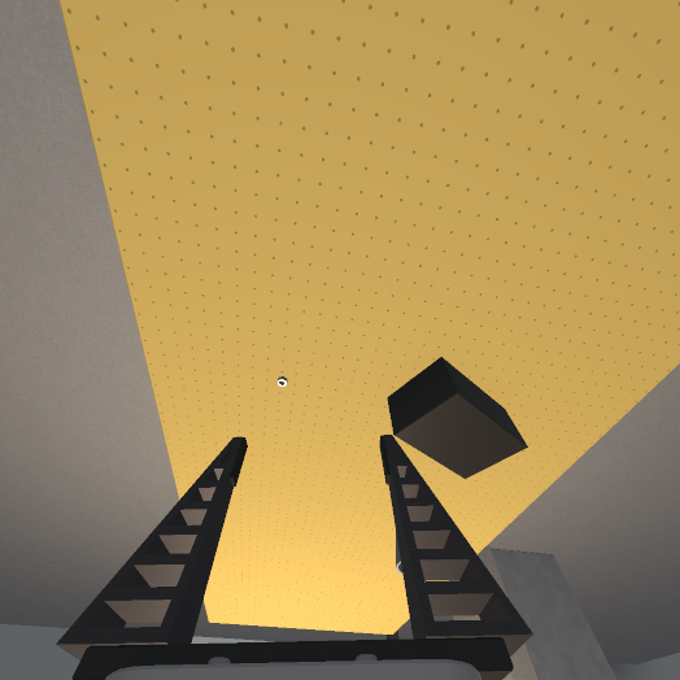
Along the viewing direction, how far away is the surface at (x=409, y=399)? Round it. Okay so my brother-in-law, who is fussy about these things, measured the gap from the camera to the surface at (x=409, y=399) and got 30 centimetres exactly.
30 centimetres
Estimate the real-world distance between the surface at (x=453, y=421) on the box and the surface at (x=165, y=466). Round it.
About 160 centimetres
